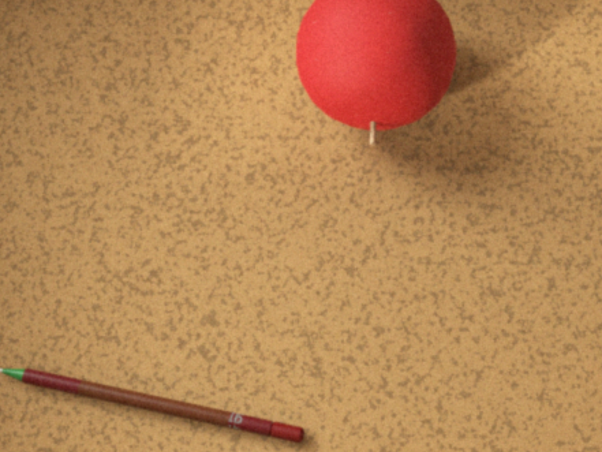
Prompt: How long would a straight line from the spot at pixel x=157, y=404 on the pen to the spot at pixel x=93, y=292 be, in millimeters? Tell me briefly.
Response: About 63 mm.

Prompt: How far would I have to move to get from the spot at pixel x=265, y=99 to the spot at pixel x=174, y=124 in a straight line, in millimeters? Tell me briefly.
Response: Straight line: 45 mm.

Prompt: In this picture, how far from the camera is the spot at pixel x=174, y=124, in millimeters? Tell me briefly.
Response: I'd estimate 615 mm.

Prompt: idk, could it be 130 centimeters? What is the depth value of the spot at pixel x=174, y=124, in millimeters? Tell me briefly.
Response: 615 mm, roughly.

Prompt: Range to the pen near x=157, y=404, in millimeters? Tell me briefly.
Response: That's 569 mm.

